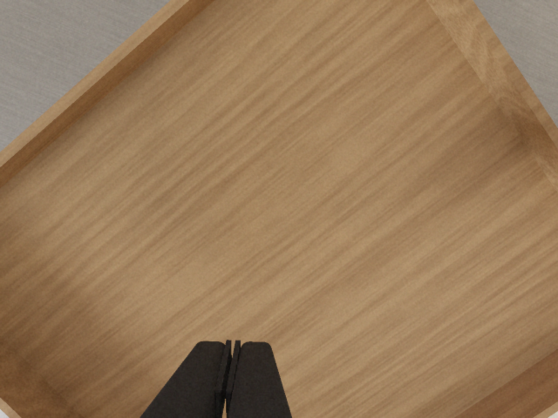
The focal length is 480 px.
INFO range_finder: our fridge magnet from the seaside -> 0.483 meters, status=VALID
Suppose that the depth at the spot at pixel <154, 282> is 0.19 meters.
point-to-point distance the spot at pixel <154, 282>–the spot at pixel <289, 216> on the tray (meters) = 0.06
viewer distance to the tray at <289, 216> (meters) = 0.184
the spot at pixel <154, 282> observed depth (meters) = 0.19
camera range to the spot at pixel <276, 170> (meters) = 0.18
